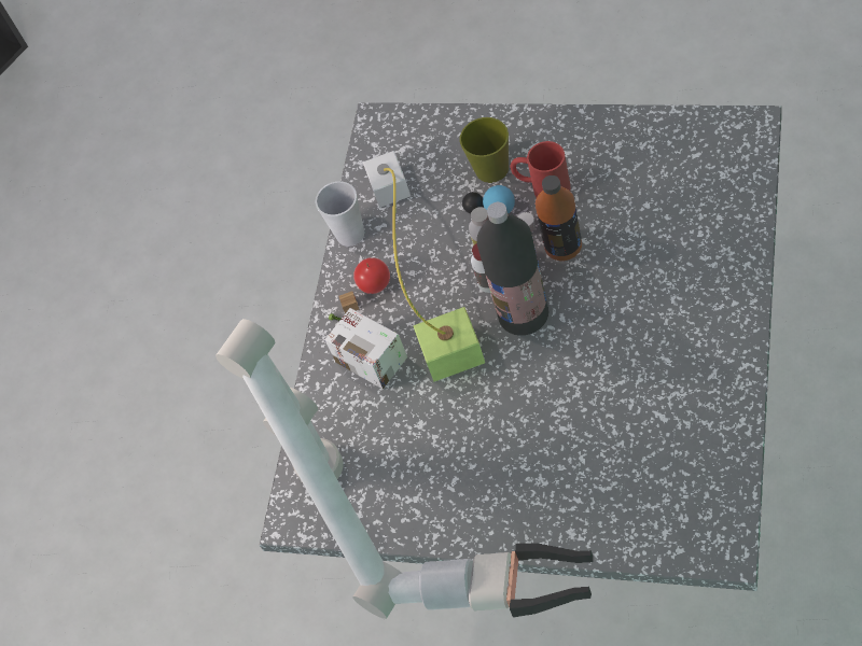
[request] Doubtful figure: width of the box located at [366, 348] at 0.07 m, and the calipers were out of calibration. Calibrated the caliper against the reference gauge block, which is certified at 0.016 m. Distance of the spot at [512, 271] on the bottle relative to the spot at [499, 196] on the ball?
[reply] 0.29 m
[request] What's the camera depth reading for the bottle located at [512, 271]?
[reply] 2.39 m
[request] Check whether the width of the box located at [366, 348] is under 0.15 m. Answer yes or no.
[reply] yes
